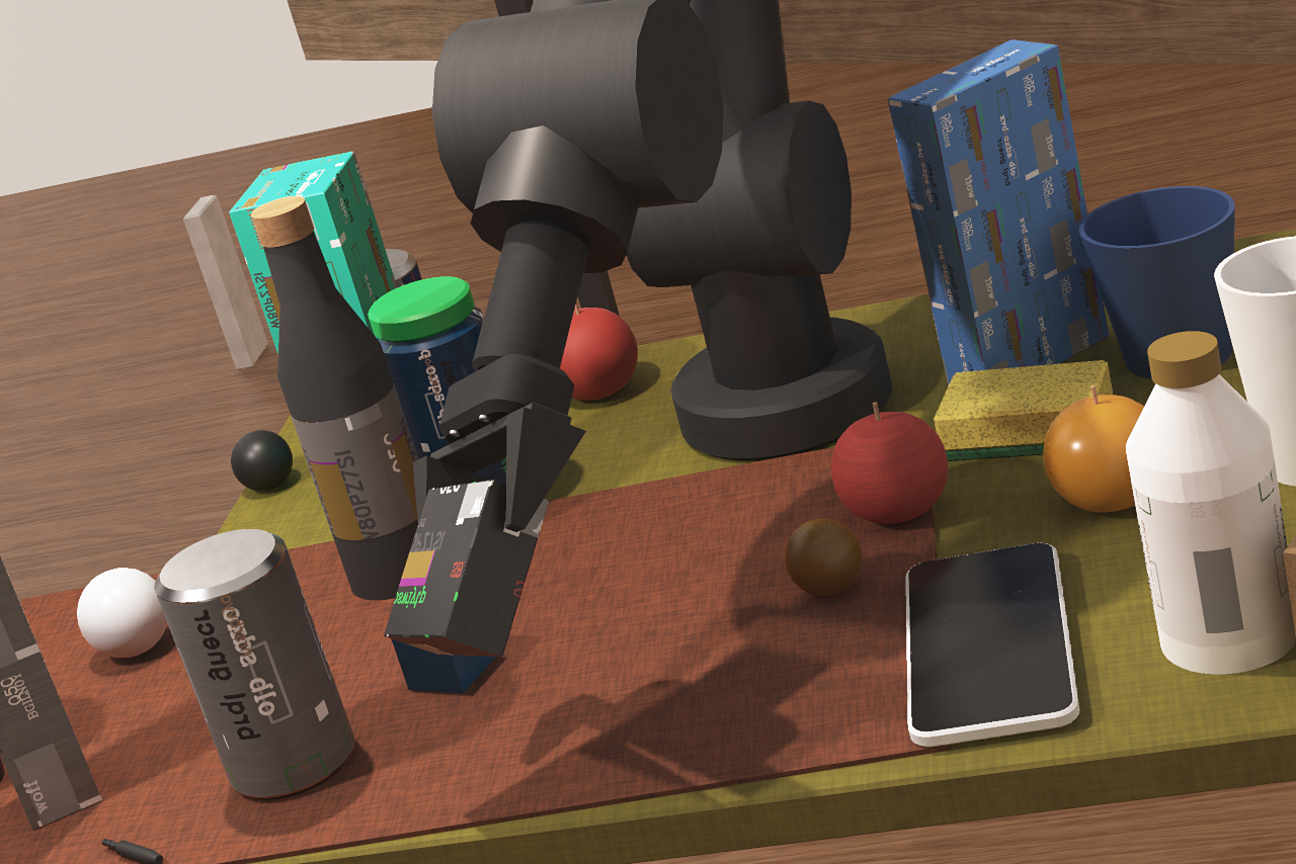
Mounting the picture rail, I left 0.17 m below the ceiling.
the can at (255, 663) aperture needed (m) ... 0.064
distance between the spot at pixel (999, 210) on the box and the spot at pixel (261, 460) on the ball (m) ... 0.498
